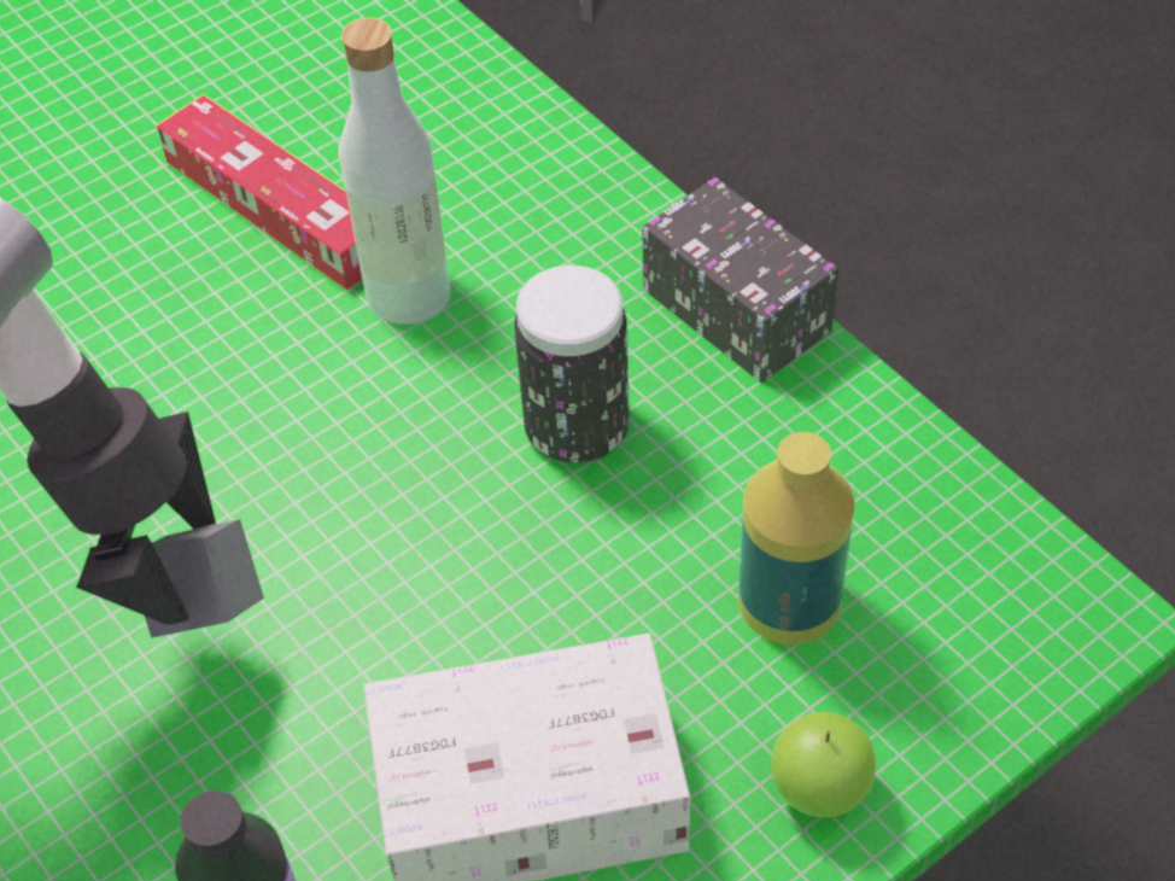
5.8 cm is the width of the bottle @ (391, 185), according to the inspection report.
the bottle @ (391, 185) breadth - 5.8 cm.
